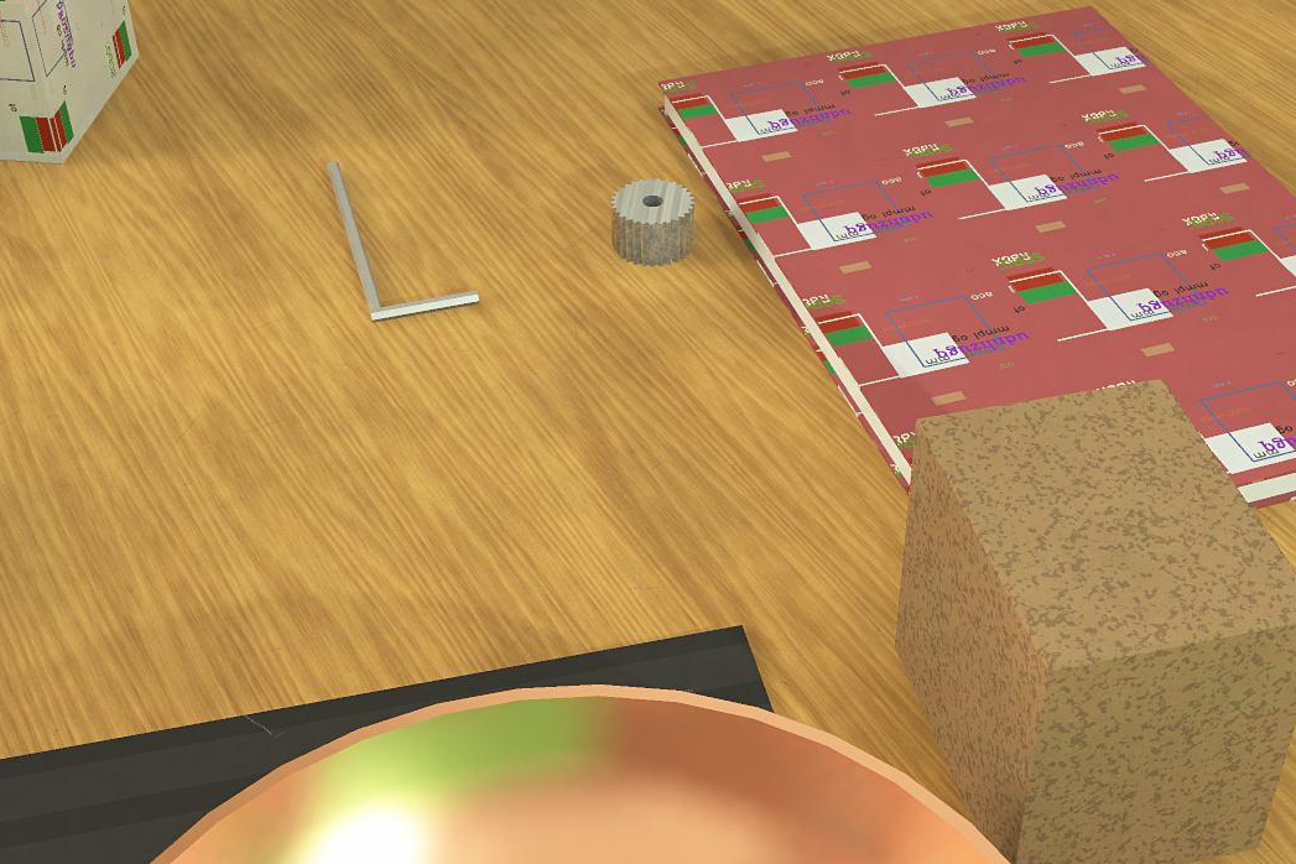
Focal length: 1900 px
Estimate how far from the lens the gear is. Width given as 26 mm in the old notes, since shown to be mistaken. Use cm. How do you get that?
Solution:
True span ≈ 2.4 cm
Edges: (612, 222), (693, 222)
Span in the image = 693 - 612 = 81 px
Depth = focal length × true span / span in the image = 1900 × 2.4 / 81 = 56.3 cm
